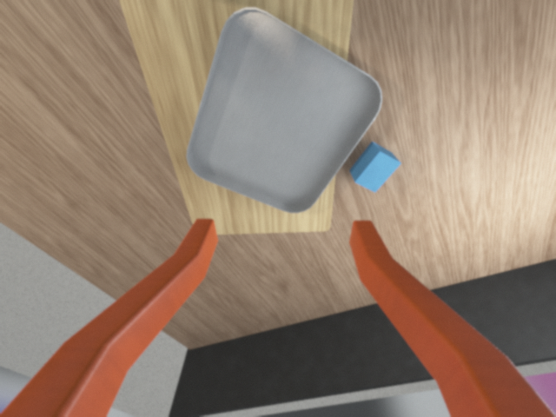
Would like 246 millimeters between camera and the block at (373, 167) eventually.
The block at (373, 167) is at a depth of 422 millimeters.
